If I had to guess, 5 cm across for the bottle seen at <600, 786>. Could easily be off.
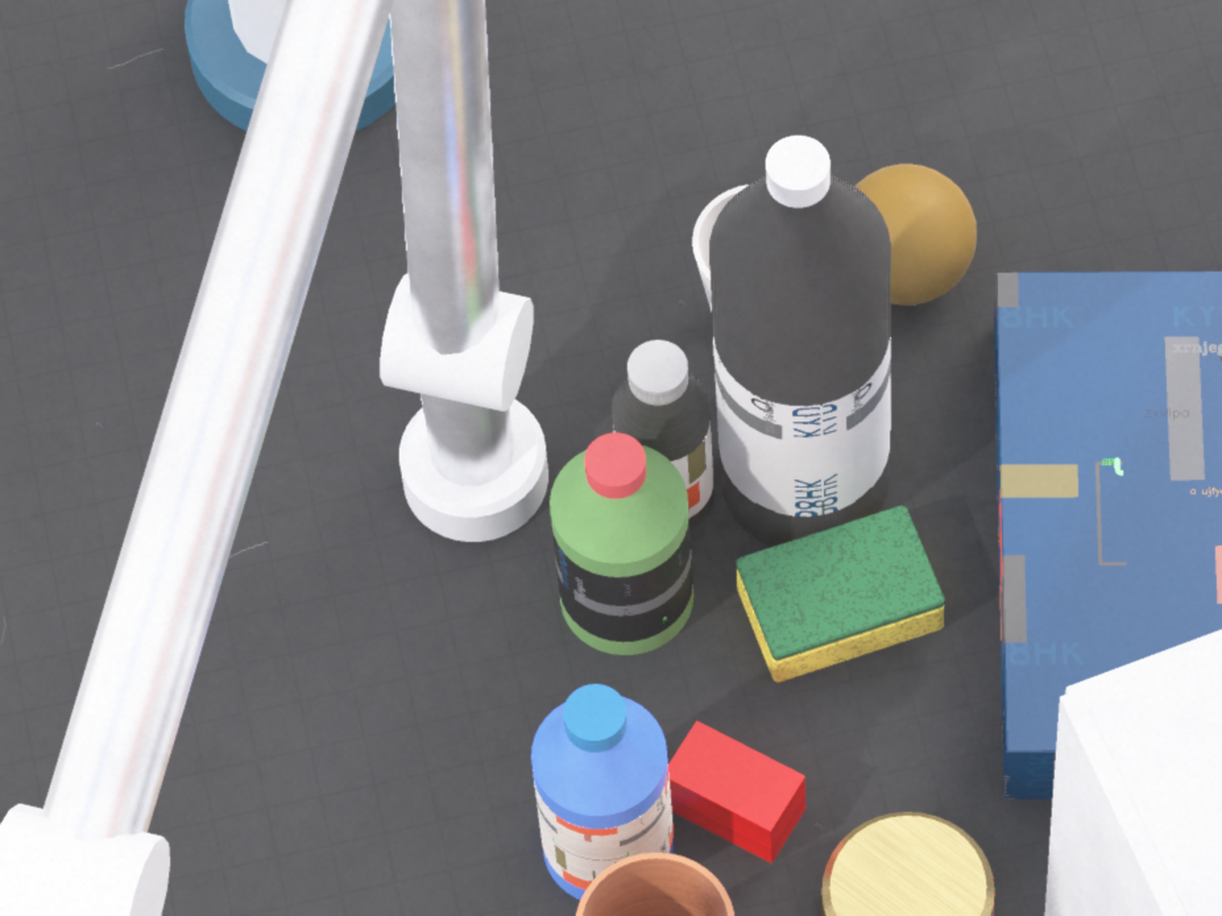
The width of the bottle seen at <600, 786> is 6 cm.
